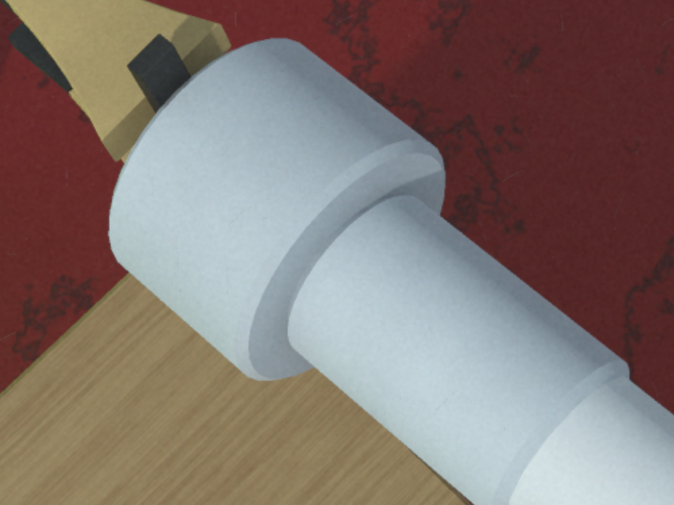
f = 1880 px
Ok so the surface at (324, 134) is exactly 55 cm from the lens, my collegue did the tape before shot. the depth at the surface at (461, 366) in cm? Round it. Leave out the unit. 53
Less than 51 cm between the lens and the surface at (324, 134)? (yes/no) no
